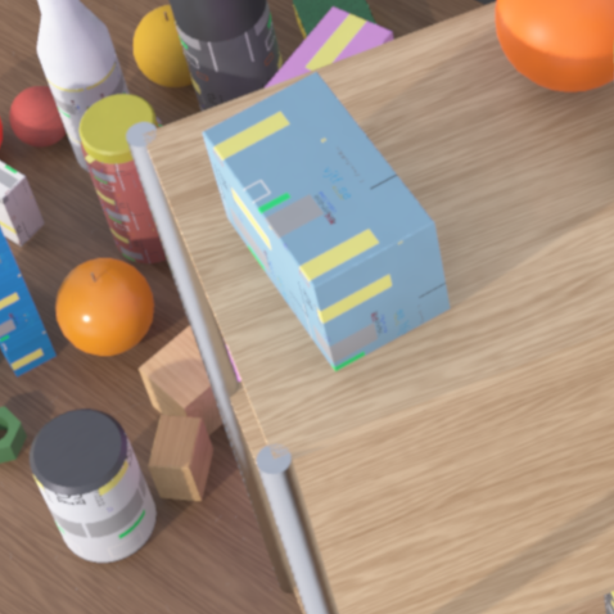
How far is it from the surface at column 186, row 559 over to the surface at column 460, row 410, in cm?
36
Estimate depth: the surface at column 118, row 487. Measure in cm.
172
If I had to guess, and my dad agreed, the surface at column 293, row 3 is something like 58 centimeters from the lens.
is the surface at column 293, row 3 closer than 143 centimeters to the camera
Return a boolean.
false
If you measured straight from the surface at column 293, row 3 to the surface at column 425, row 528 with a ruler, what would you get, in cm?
72
